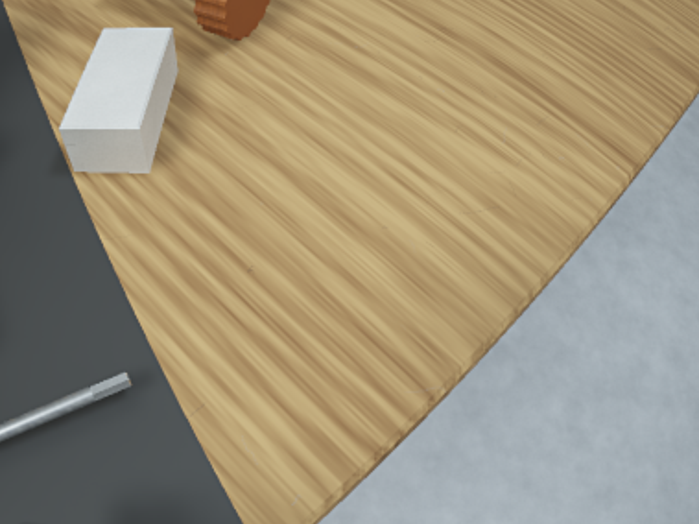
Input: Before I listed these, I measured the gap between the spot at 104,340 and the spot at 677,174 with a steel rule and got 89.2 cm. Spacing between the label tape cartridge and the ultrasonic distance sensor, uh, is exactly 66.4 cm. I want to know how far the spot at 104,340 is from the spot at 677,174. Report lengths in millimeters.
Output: 892 mm
